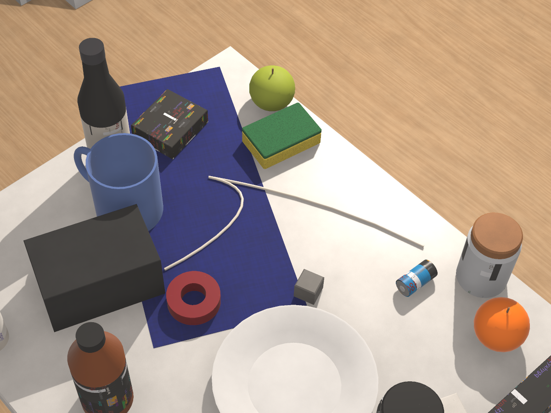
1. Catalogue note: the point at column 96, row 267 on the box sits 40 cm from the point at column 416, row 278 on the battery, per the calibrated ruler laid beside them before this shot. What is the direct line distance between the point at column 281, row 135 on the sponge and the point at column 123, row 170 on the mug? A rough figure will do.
22 cm
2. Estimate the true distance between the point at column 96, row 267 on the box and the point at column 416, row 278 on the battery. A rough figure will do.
40 cm
